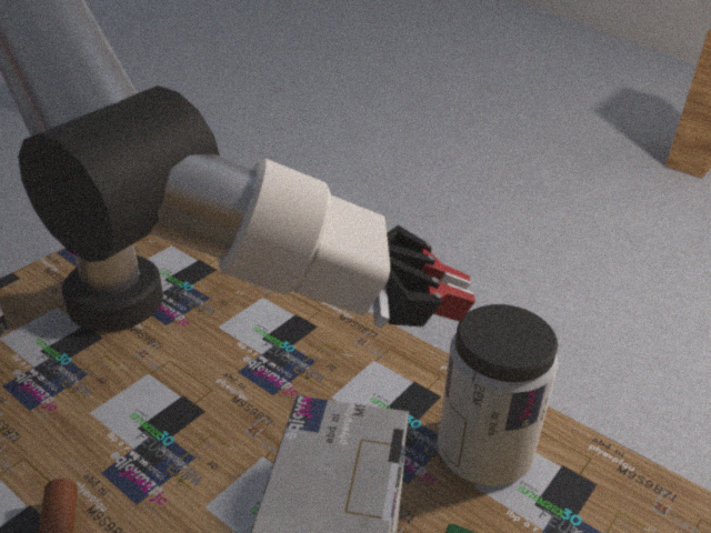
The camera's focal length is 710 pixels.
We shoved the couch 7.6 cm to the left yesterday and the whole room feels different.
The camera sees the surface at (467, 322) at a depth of 55.2 cm.
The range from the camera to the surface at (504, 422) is 53.9 cm.
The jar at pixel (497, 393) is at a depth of 52.3 cm.
